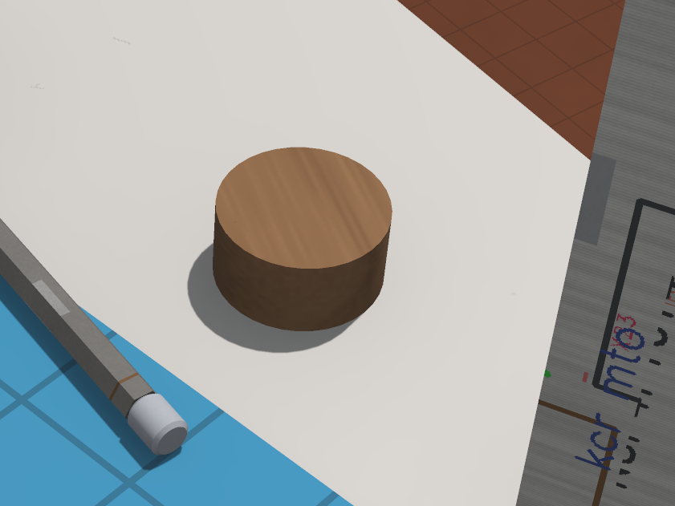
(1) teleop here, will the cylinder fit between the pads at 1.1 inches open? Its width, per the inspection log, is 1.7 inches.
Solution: no
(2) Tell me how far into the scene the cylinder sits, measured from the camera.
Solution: 20.2 inches
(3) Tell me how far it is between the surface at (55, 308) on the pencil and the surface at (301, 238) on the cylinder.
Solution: 2.5 inches
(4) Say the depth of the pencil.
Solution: 20 inches
